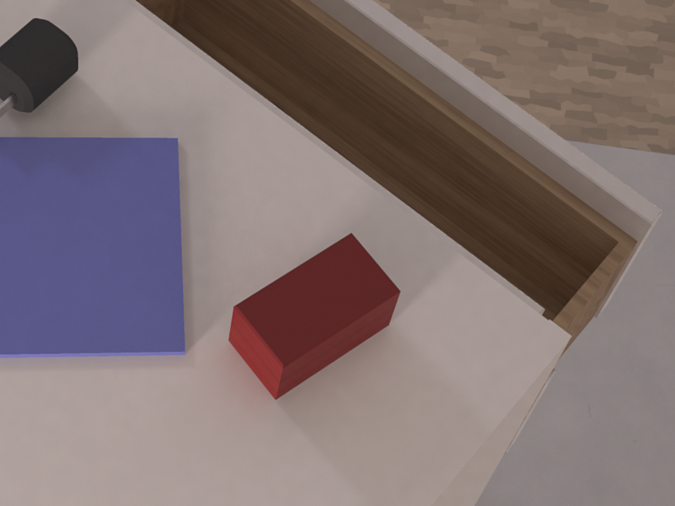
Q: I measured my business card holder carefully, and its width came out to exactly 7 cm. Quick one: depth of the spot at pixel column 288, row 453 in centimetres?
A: 68.4
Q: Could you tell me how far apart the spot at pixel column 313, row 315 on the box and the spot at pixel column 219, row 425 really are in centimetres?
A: 6
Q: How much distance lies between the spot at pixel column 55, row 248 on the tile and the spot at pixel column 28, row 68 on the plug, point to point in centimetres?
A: 8
